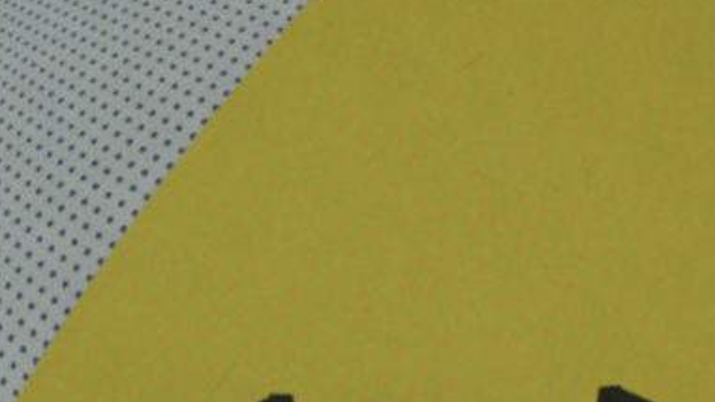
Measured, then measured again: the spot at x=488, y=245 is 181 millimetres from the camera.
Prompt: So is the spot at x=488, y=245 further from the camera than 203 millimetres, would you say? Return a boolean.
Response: False

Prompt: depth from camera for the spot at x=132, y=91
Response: 938 millimetres.

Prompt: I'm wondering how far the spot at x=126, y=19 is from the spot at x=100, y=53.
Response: Straight line: 83 millimetres.

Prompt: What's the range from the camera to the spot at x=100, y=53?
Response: It's 976 millimetres away.

